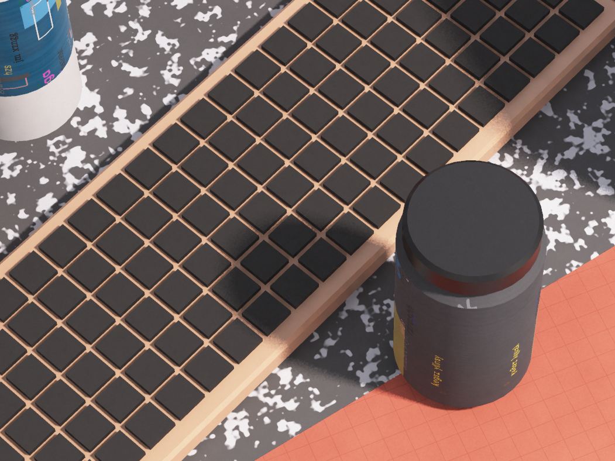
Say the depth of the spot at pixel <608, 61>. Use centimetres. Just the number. 112.5
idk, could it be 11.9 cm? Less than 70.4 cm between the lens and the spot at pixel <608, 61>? no
